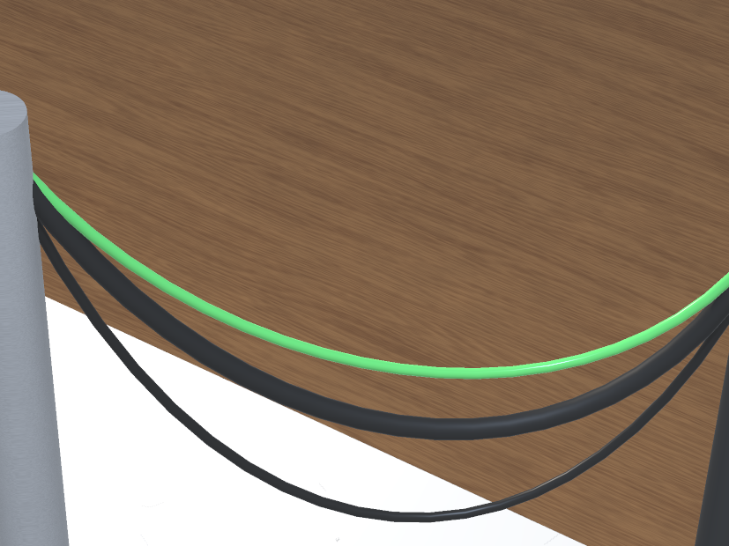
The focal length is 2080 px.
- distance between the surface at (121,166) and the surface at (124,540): 166.9 centimetres
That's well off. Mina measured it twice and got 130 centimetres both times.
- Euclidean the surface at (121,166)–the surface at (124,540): 130 centimetres
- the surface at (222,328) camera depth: 180.6 centimetres
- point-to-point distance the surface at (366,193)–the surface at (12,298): 148.6 centimetres
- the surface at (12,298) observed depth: 47.8 centimetres
